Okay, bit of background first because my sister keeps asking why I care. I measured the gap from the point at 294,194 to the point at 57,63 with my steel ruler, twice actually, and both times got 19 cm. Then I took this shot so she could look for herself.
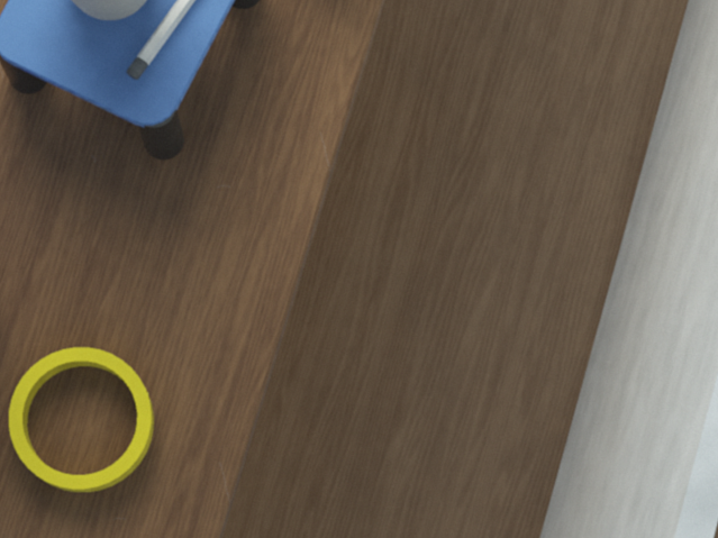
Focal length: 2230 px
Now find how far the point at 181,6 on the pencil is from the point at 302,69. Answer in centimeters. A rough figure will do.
13
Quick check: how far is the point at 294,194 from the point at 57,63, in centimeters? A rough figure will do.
19
